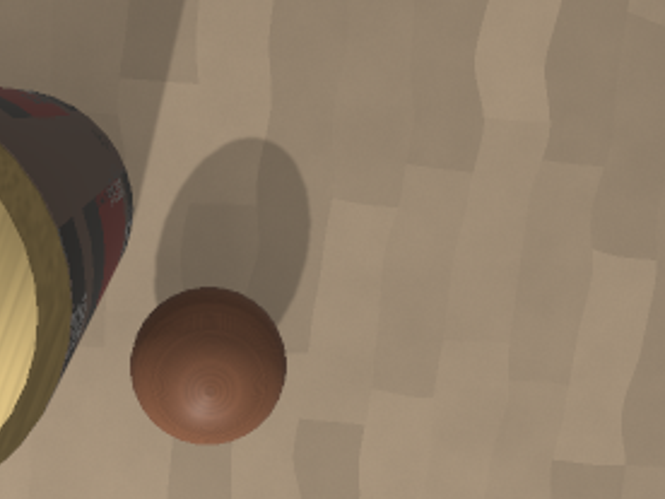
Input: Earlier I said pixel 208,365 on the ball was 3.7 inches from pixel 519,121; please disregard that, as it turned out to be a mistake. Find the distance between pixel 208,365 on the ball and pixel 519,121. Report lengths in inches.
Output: Approx. 4.6 inches.
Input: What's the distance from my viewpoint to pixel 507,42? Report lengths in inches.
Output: Approx. 9.3 inches.
